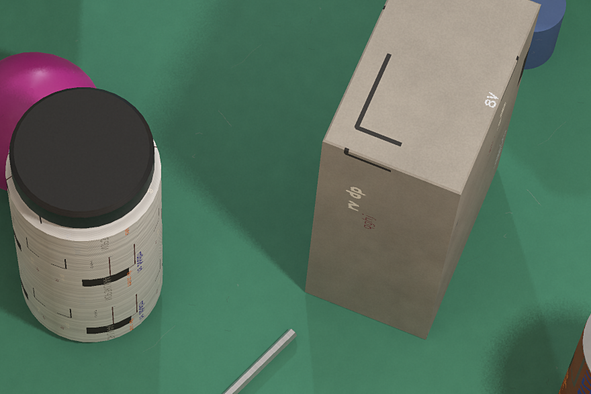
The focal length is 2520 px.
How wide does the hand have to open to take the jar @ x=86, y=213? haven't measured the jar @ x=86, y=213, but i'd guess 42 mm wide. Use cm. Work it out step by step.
Depth ≈ 106.4 cm
Edge pixels: (12, 216), (161, 212)
Apparent size = √((161 − 12)² + (216 − 212)²) = 149 px
Physical size = depth × apparent size ÷ focal length = 106.4 × 149 ÷ 2520 = 6.3 cm
